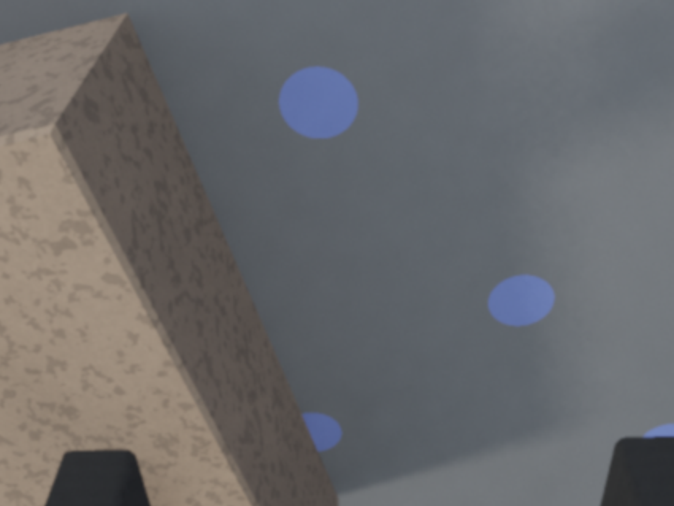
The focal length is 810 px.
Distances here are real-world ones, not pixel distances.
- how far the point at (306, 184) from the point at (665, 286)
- 0.072 meters.
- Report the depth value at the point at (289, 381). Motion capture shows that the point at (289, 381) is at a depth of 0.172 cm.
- I think there's been a mix-up: it looks like 0.172 meters, not 0.172 cm.
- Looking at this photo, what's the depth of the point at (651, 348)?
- 0.164 meters.
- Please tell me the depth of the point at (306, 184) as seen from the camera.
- 0.143 meters.
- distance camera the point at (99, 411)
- 0.124 meters.
